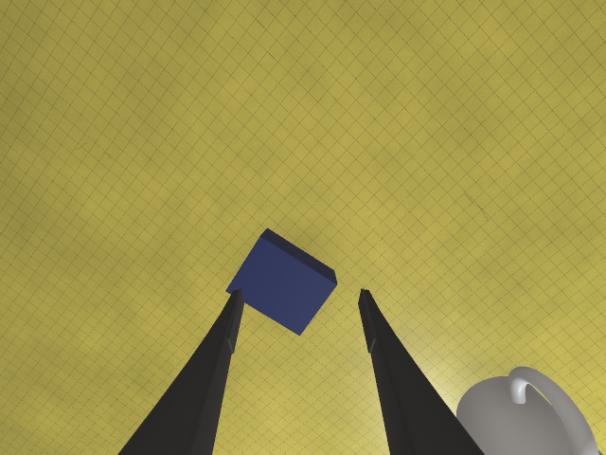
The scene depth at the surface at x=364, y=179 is 17.2 cm.
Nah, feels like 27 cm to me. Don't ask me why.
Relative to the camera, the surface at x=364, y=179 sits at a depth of 17.2 cm.
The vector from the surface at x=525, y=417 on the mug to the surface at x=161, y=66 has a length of 32.8 cm.
